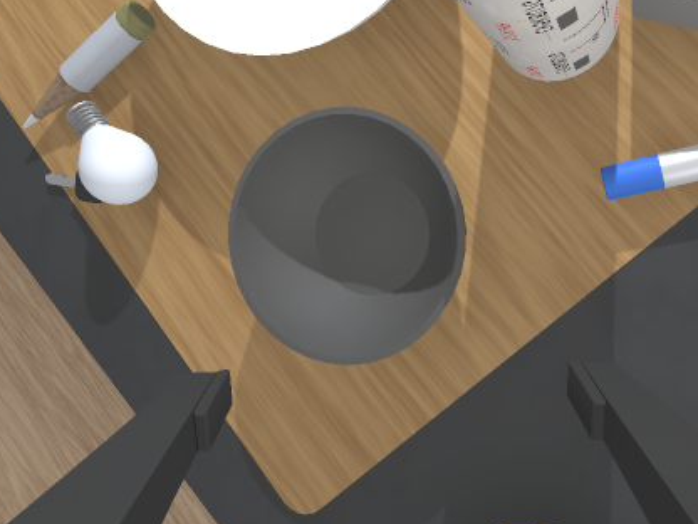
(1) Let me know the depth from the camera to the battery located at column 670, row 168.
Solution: 25.1 centimetres
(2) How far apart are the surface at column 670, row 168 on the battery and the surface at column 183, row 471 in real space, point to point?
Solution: 21.9 centimetres
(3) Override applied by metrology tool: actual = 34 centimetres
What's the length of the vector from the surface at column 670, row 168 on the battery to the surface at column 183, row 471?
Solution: 34 centimetres
